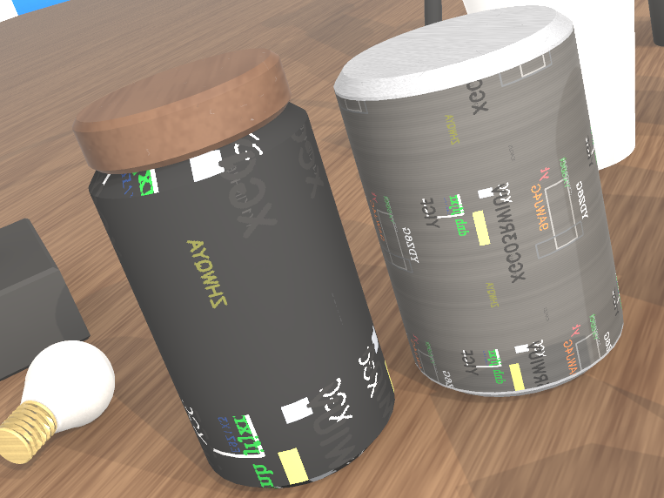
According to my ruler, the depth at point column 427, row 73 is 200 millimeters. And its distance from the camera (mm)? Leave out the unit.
200

